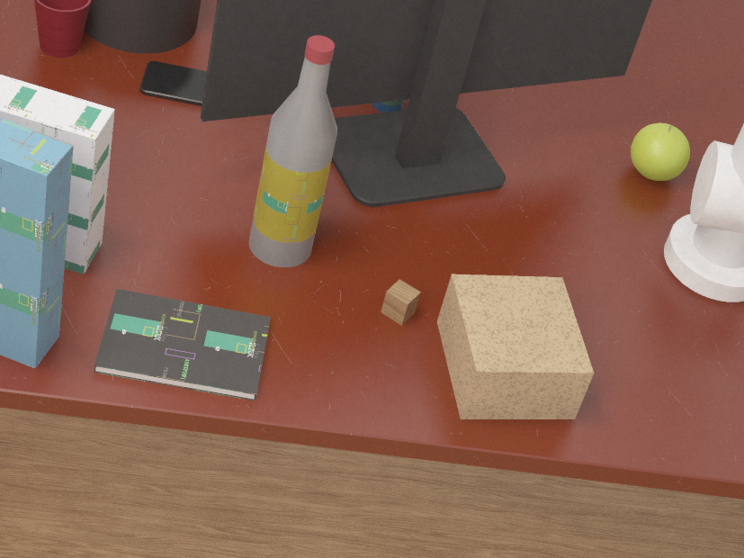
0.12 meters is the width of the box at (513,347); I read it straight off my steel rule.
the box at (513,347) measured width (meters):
0.12
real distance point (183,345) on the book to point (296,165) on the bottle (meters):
0.17
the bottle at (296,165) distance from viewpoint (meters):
1.25
